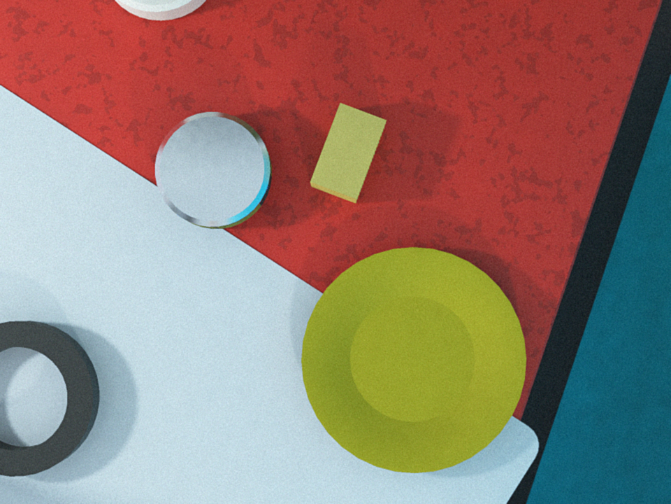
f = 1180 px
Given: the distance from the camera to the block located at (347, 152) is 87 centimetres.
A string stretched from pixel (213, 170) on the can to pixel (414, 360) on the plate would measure 21 centimetres.
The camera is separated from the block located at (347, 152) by 87 centimetres.
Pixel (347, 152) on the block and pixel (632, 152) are 100 centimetres apart.
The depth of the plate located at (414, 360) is 89 centimetres.
